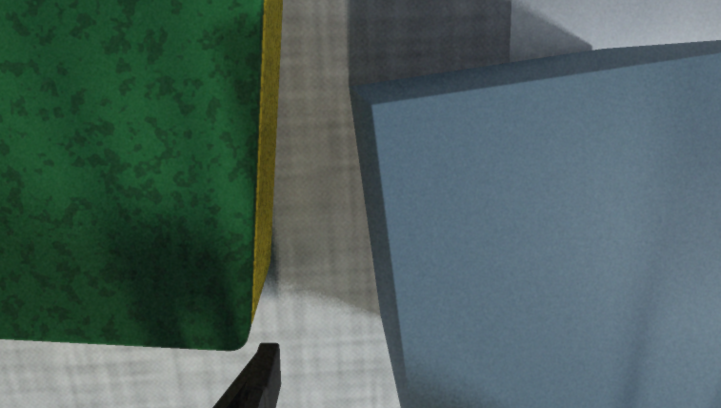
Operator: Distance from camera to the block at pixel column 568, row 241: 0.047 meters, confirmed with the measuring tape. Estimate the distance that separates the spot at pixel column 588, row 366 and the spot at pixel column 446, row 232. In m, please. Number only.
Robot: 0.022
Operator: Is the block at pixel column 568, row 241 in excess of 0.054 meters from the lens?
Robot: No
